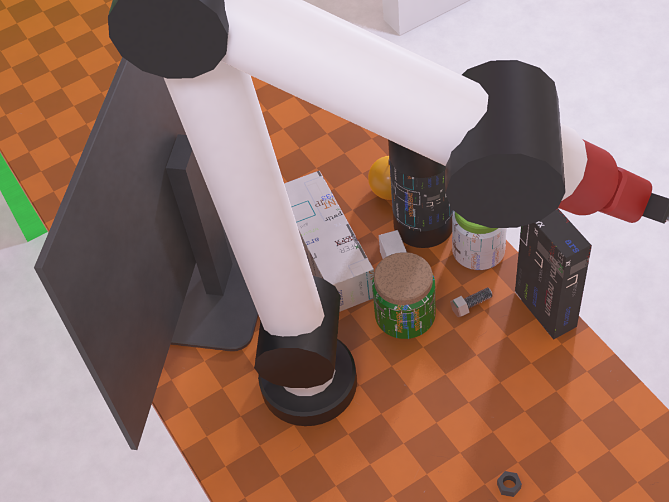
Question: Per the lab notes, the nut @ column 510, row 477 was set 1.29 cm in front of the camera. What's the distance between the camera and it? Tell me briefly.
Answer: 1.29 cm can't be right. It looks like about 1.29 meters.

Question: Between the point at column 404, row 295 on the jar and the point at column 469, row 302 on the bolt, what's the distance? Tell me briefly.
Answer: 0.12 meters

